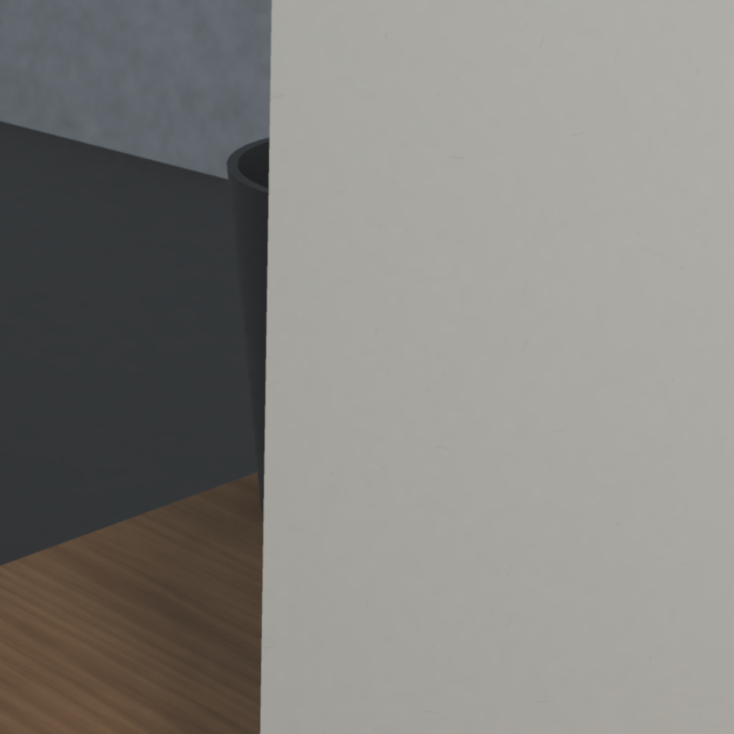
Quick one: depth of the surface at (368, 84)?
around 0.443m
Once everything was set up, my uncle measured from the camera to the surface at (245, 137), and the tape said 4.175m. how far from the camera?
4.175m
